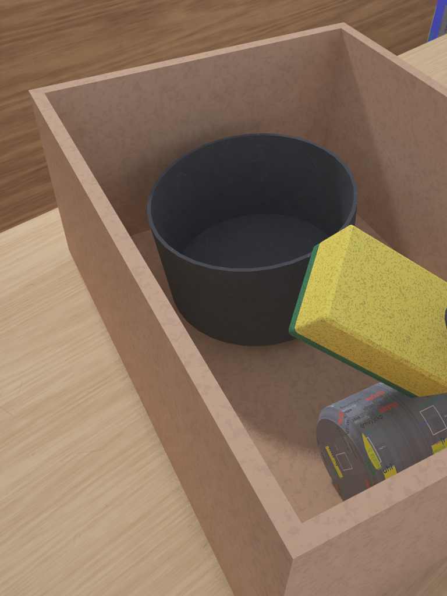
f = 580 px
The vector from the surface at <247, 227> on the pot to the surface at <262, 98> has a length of 123 millimetres.
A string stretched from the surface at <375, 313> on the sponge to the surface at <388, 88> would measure 274 millimetres.
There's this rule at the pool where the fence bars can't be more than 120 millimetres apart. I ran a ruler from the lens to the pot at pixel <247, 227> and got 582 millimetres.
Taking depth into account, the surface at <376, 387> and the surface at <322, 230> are 214 millimetres apart.
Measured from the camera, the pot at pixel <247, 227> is 582 millimetres away.
